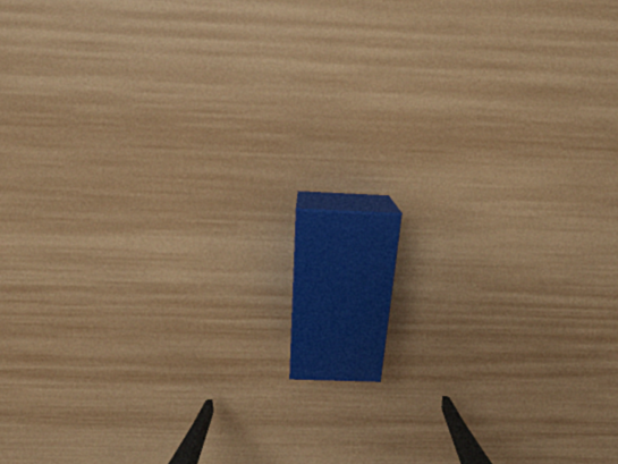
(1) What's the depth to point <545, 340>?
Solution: Measured from the camera, point <545, 340> is 15 cm away.
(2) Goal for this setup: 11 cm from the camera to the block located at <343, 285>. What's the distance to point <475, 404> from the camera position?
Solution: The camera is separated from point <475, 404> by 16 cm.
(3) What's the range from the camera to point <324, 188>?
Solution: The camera depth at point <324, 188> is 13 cm.
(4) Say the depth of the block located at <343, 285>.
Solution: The block located at <343, 285> has a depth from the camera of 11.8 cm.
